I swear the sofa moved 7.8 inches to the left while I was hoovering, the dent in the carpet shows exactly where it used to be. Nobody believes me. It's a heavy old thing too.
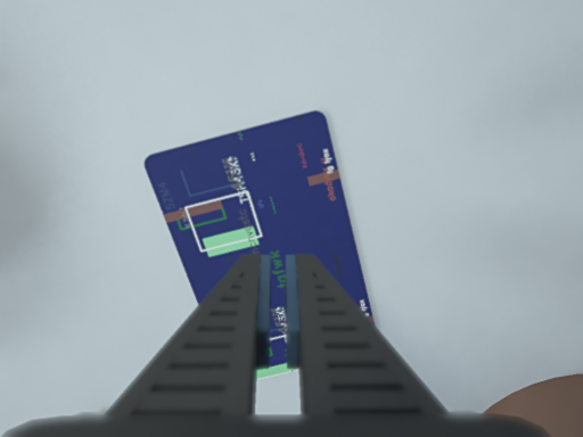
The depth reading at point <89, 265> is 6.4 inches.
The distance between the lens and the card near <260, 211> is 6.1 inches.
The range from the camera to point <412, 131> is 5.9 inches.
